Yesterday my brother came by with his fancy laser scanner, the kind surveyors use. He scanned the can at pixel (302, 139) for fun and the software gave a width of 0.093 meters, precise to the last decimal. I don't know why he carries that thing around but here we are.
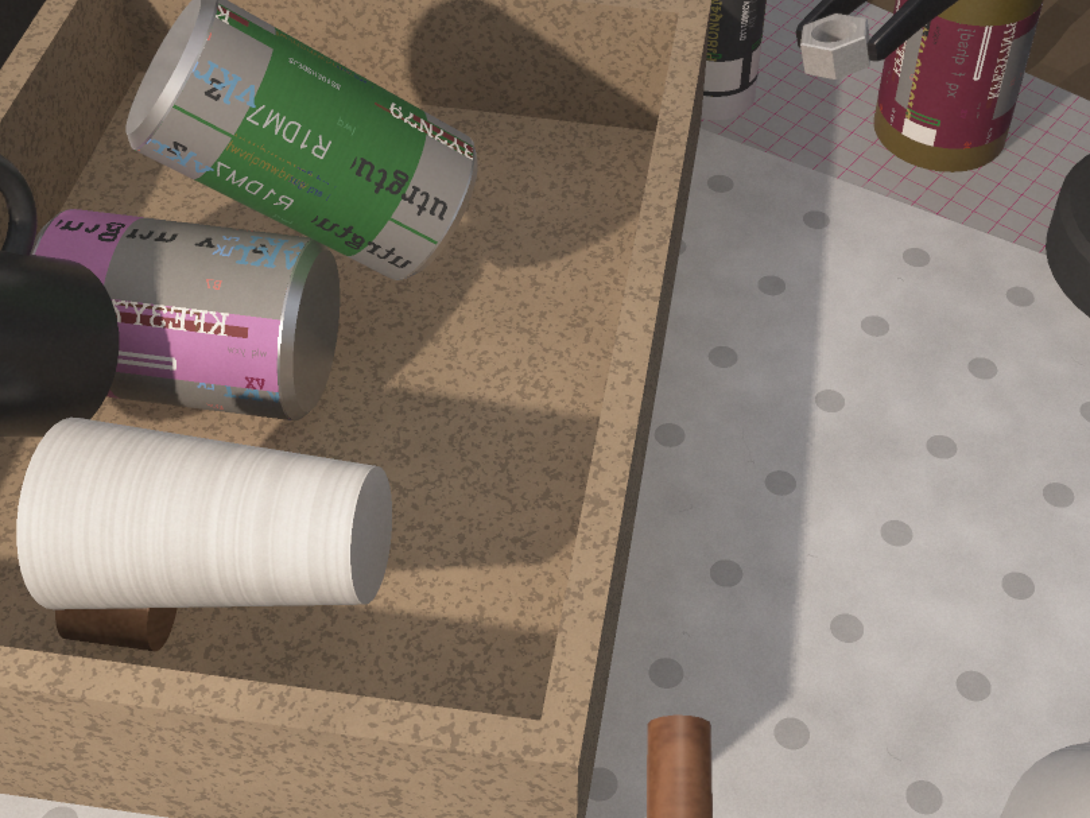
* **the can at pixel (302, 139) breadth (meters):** 0.093
